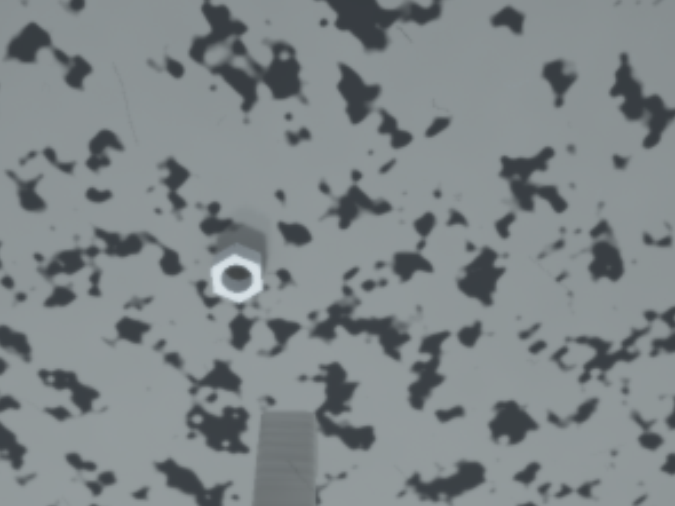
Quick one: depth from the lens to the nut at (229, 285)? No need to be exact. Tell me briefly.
About 24 centimetres from the camera.

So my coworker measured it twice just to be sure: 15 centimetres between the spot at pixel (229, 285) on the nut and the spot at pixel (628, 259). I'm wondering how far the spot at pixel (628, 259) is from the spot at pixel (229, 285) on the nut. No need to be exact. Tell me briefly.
The stated value is 15 centimetres.

